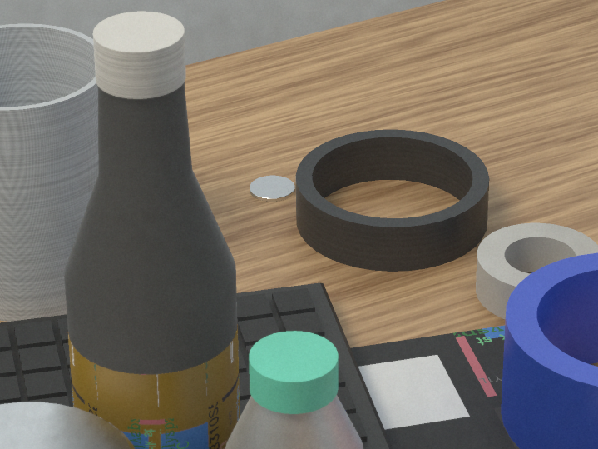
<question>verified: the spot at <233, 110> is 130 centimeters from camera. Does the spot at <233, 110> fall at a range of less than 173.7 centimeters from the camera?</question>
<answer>yes</answer>
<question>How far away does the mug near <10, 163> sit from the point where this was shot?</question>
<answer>about 106.9 centimeters</answer>
